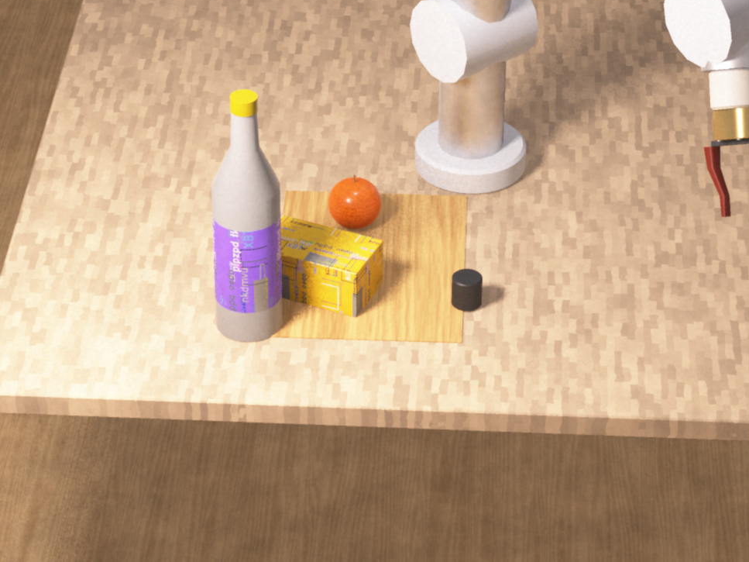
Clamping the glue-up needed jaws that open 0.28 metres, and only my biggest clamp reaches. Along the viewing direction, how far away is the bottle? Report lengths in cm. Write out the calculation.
True span ≈ 7.4 cm
Edge pixels: (212, 216), (280, 214)
Span in the image = √((280 − 212)² + (216 − 214)²) = 68 px
Focal length ≈ 2750 px
Depth = focal length × true span / span in the image = 2750 × 7.4 / 68 = 299.3 cm
